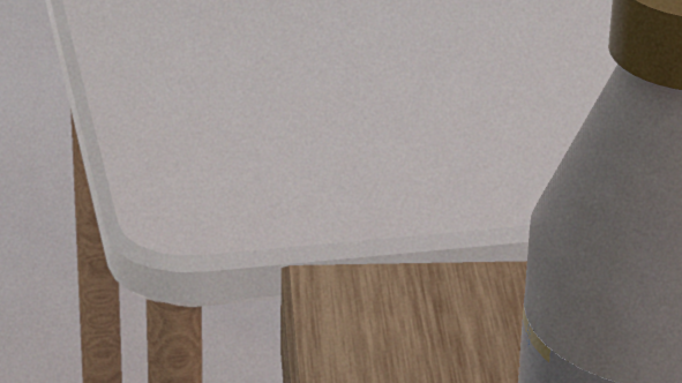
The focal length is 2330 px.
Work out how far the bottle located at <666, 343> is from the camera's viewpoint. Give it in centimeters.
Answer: roughly 38.7cm
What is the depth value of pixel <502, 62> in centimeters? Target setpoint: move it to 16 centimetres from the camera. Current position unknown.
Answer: roughly 133.7cm
